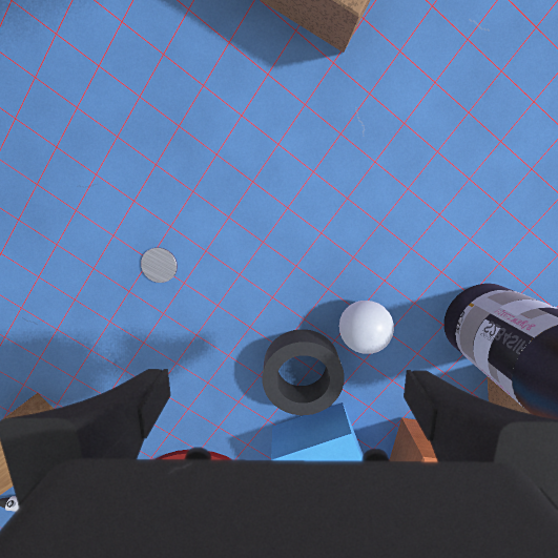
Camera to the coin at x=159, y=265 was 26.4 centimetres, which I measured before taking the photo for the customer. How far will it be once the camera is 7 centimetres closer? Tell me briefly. It works out to 19.4 centimetres.
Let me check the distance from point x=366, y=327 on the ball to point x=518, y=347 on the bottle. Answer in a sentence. In the real scene, point x=366, y=327 on the ball and point x=518, y=347 on the bottle are separated by 9 centimetres, point to point.
